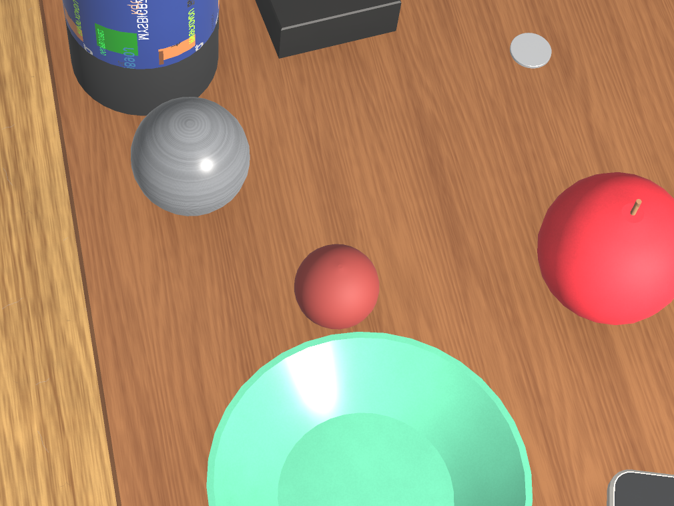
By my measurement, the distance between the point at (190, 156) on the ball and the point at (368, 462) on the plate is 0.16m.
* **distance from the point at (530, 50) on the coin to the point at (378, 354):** 0.21m
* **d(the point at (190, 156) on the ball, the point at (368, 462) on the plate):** 0.16m
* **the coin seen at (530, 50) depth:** 0.75m
